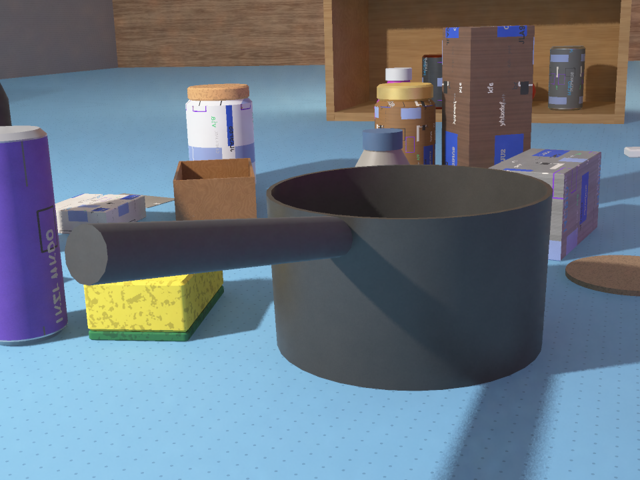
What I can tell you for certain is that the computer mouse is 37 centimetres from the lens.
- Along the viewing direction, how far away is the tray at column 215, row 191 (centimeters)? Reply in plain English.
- The scene depth at the tray at column 215, row 191 is 83.6 centimetres.
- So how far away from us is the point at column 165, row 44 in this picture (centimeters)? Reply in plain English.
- The camera sees the point at column 165, row 44 at a depth of 452.2 centimetres.
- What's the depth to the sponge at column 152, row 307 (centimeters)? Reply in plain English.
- The range from the camera to the sponge at column 152, row 307 is 52.1 centimetres.
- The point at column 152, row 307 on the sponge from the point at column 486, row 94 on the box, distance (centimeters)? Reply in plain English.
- The 3D distance between the point at column 152, row 307 on the sponge and the point at column 486, row 94 on the box comes to 41.4 centimetres.
